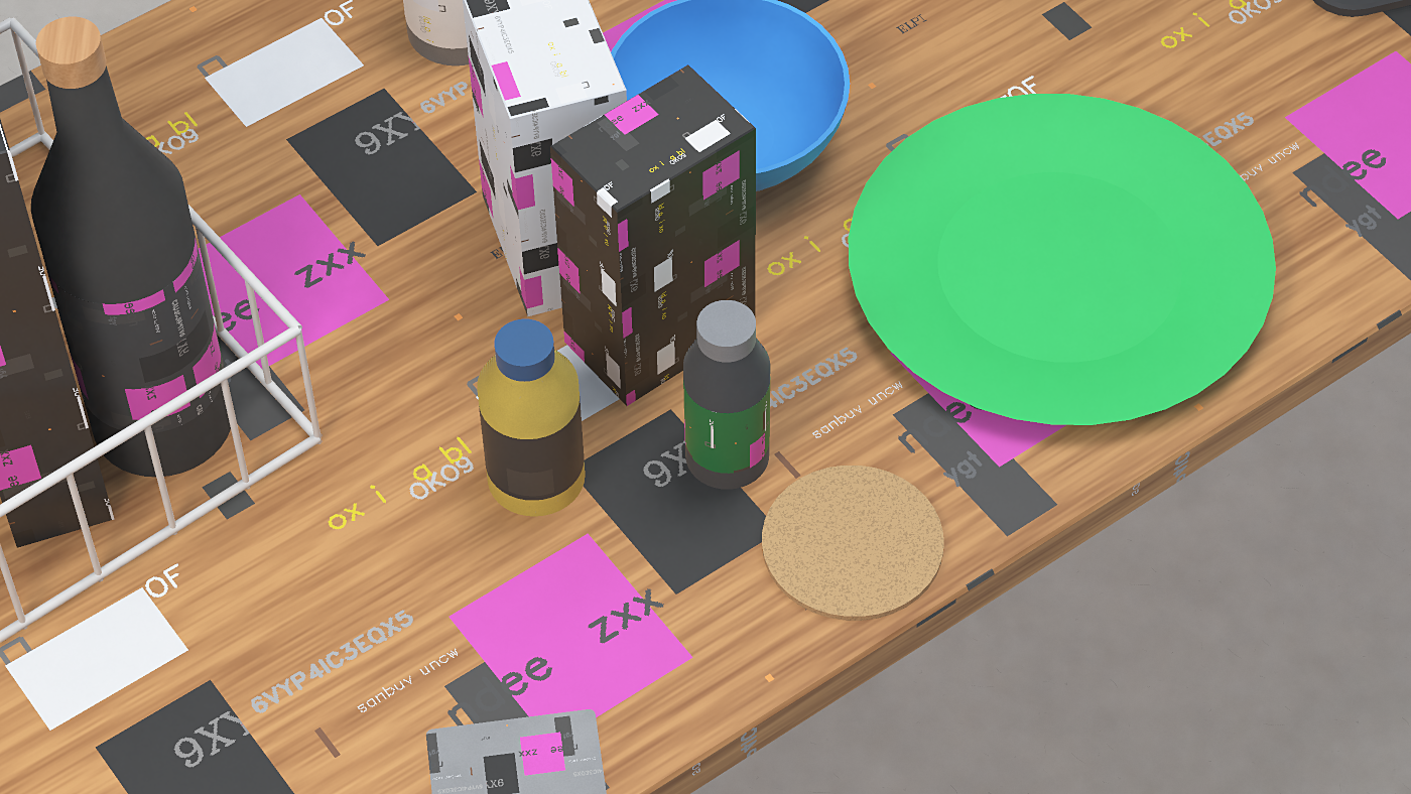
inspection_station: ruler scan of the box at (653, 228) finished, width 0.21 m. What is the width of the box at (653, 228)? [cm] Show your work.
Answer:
True size = 21.0 cm (your figure)
Answer: 21.0 cm
